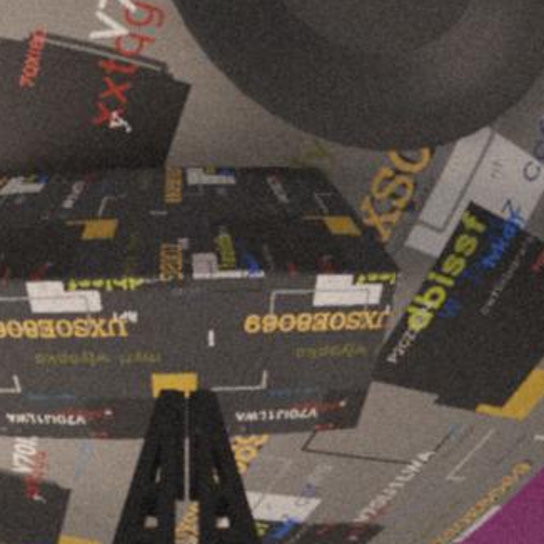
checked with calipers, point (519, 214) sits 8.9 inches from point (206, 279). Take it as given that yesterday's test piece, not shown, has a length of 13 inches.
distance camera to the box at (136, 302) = 5.4 inches.
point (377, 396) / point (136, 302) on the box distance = 9.5 inches.
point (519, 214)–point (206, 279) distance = 8.9 inches.
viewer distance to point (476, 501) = 18.1 inches.
